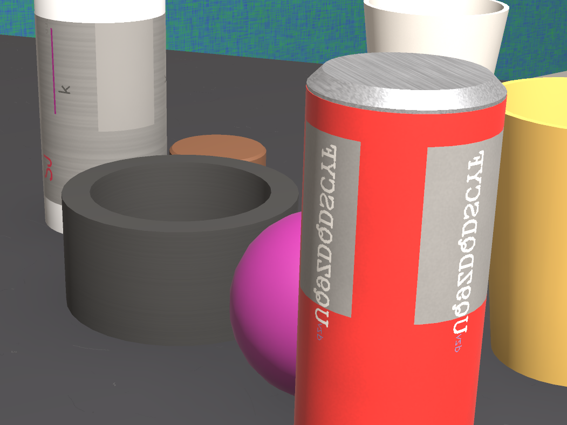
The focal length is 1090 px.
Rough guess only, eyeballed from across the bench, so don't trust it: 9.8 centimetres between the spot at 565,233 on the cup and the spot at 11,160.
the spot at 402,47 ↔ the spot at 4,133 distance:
26.6 centimetres
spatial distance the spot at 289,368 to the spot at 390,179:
11 centimetres
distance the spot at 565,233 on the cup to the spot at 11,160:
37.2 centimetres
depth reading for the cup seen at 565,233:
37.9 centimetres
